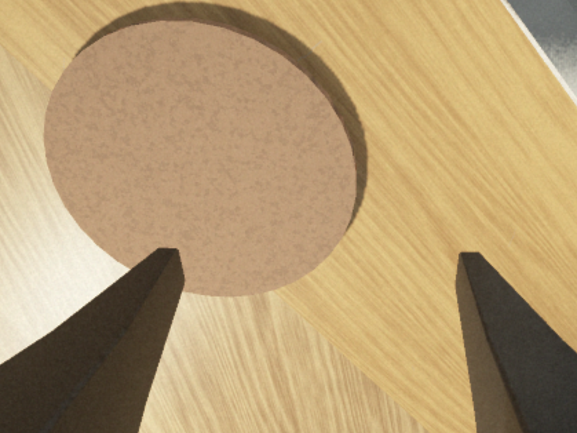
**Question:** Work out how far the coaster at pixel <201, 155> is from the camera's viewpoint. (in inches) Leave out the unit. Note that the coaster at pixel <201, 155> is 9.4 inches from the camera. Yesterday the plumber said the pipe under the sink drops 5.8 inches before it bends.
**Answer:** 9.4

